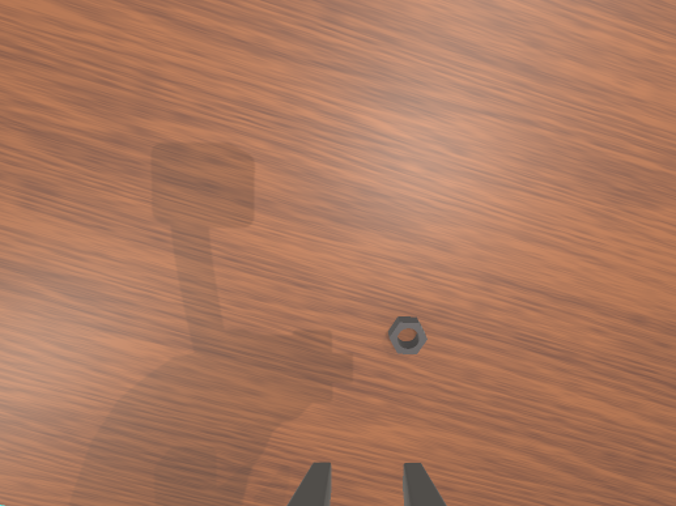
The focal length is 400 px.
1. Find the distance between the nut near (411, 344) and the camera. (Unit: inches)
~12.3 in
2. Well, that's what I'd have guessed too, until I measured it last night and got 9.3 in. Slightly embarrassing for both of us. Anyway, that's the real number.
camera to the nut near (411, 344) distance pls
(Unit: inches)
9.3 in
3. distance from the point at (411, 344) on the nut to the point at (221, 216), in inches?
~5.2 in
